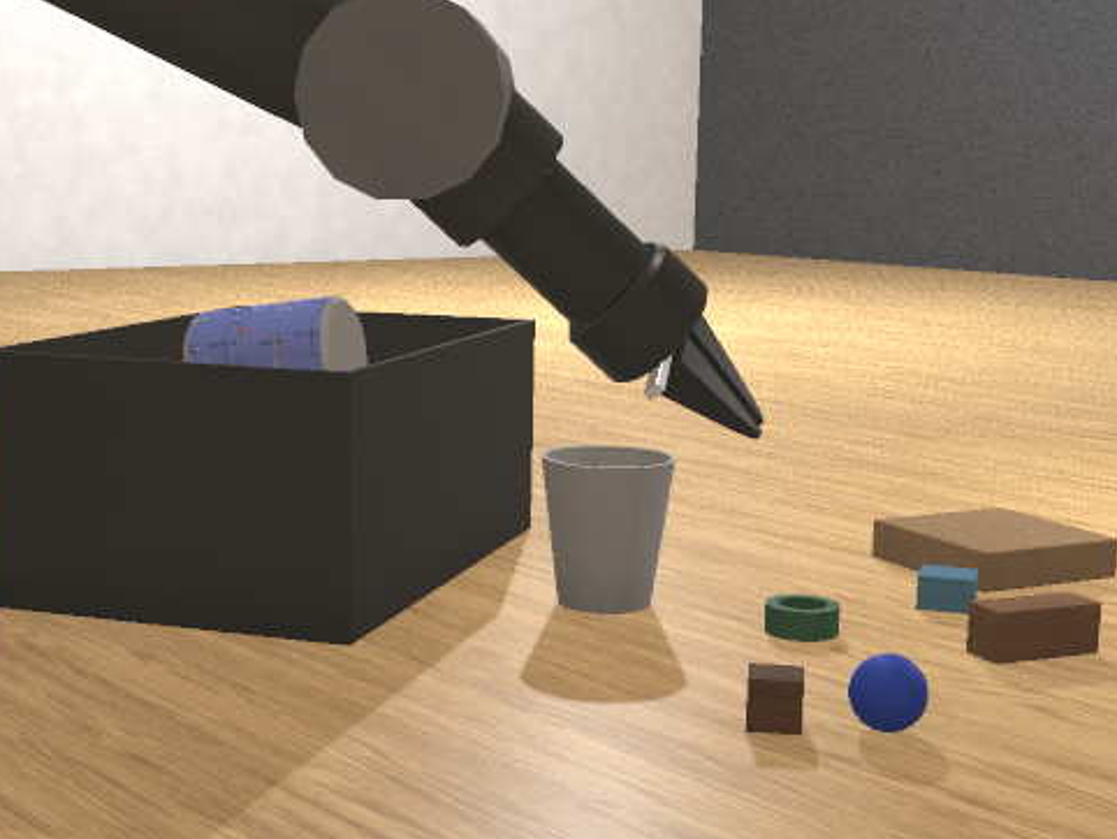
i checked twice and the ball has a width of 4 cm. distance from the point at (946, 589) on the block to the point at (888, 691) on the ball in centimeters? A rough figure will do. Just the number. 29
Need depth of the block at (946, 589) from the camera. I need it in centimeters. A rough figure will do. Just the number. 119
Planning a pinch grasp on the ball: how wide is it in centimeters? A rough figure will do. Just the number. 4
